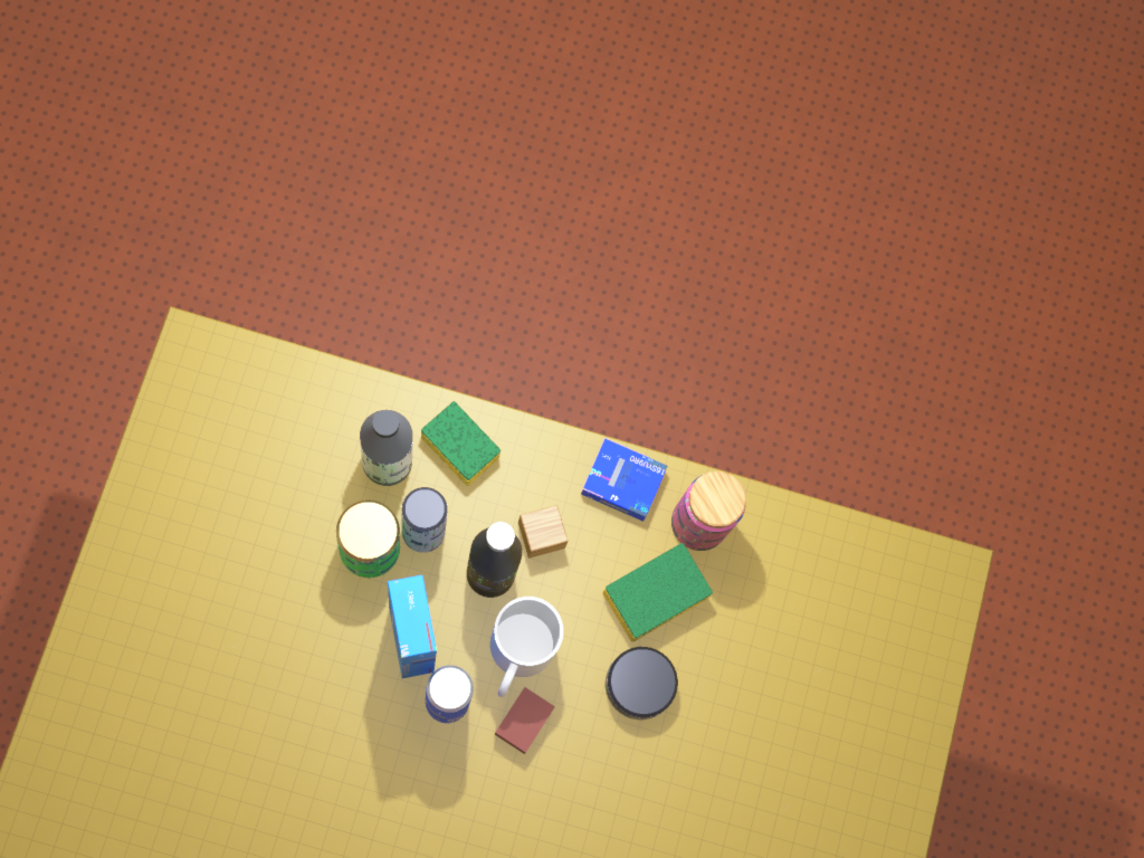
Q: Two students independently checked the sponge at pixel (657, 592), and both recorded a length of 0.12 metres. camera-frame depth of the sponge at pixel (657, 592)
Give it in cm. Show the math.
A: Real span ≈ 12.0 cm (your figure)
Opposite edges: (615, 616), (697, 568)
Span in pixels = √((697 - 615)² + (616 - 568)²) = 95 px
Focal length ≈ 1790 px
Depth = focal length · real span / span in pixels = 1790 · 12.0 / 95 = 226.1 cm
